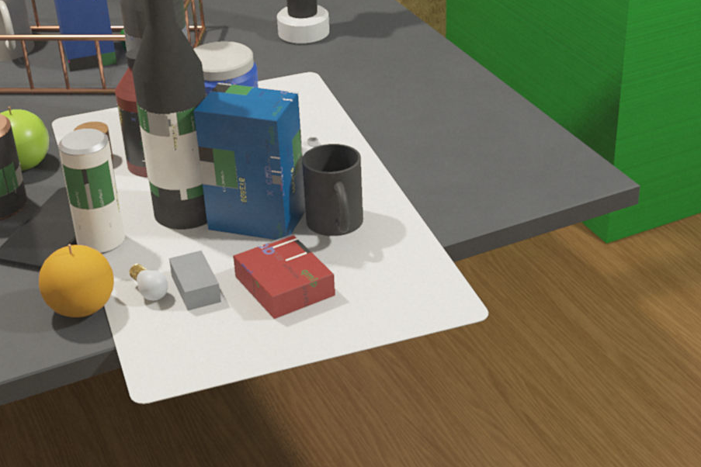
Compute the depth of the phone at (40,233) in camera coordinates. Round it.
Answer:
1.4 m
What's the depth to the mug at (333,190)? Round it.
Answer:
1.4 m
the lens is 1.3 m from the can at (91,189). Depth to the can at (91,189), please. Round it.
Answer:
1.3 m
